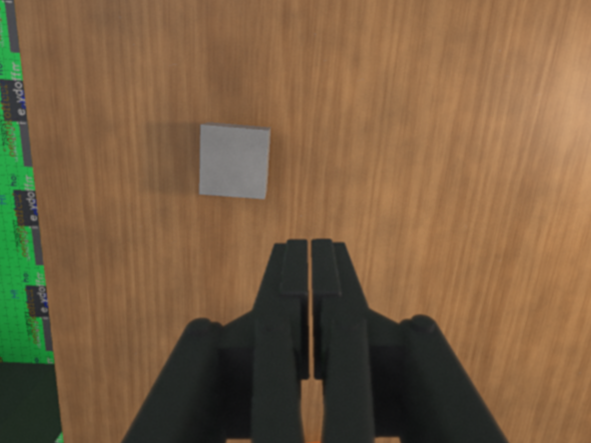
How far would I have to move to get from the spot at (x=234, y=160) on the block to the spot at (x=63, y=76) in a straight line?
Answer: 7 inches.
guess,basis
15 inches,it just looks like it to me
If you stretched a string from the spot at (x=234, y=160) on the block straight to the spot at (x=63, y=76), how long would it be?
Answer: 7 inches.
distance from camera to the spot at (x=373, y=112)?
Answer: 14 inches.
